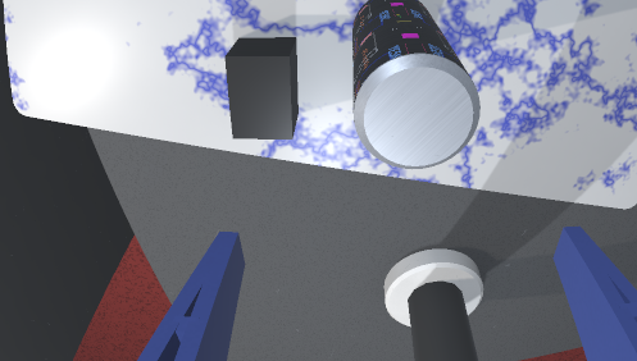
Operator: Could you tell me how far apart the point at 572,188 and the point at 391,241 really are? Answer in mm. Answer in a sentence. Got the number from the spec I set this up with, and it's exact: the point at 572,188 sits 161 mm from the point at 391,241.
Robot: I get 161 mm.
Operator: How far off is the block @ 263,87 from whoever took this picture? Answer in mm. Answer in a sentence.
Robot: The camera is 285 mm from the block @ 263,87.
